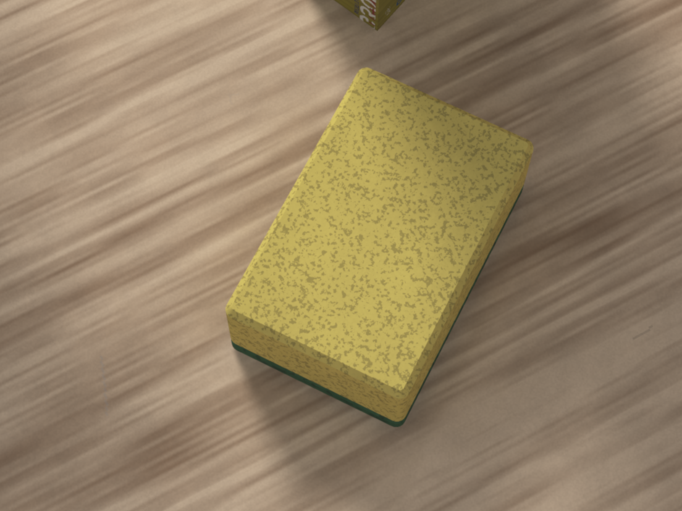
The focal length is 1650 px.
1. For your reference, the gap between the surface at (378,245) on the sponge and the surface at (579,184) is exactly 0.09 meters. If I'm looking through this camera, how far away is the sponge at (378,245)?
approx. 0.54 meters
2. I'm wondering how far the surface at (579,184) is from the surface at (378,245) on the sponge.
0.09 meters
